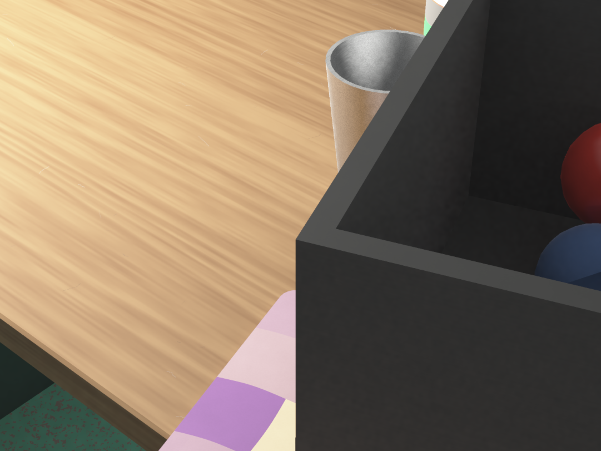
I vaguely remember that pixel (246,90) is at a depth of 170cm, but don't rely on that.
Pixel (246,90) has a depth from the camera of 89.7cm.
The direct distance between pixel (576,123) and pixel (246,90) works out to 28.4cm.
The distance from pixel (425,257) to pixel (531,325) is 4.9cm.
